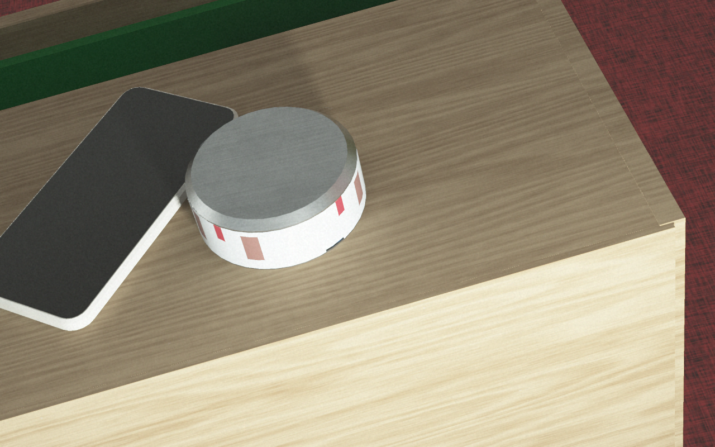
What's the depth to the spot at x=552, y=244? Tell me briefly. Roughly 64.4 centimeters from the viewpoint.
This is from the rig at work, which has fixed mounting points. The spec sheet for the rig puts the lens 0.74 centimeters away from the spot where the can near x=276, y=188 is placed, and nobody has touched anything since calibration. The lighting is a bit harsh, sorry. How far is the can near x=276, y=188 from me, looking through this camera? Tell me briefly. That 0.74 centimeters doesn't fit this picture. I'd estimate 65 centimeters.
